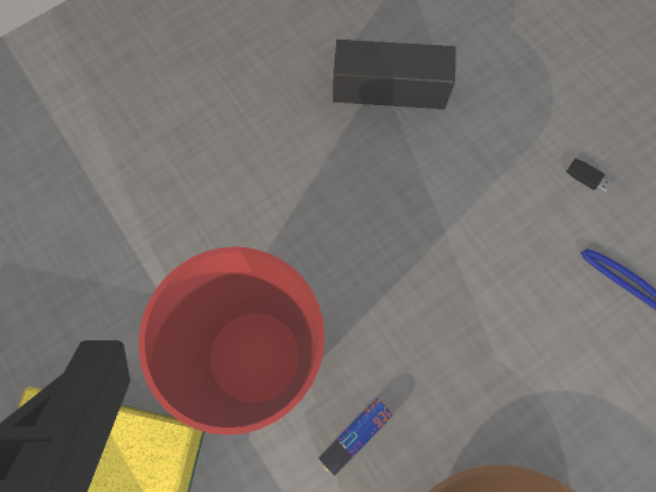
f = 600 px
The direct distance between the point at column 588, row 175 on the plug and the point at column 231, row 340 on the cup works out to 264 millimetres.
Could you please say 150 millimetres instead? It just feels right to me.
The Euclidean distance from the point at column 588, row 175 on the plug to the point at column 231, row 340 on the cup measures 264 millimetres.
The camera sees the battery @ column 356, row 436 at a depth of 358 millimetres.
